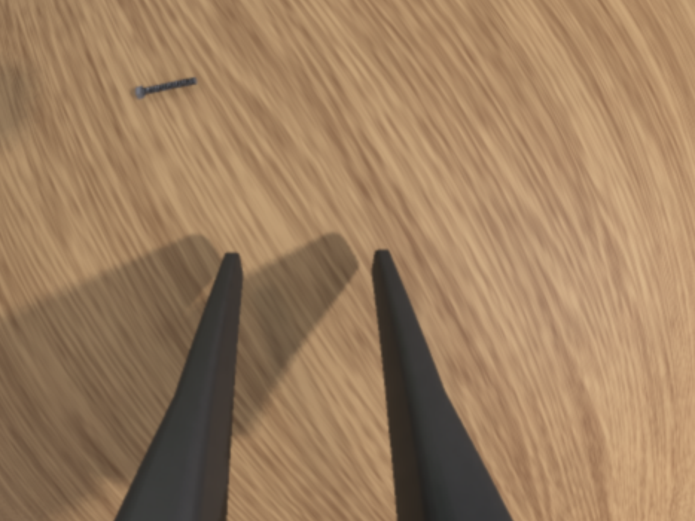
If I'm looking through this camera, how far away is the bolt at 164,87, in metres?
0.116 m

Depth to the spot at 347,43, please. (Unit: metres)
0.123 m

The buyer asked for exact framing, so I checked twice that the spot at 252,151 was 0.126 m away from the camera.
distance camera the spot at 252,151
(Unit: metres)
0.126 m

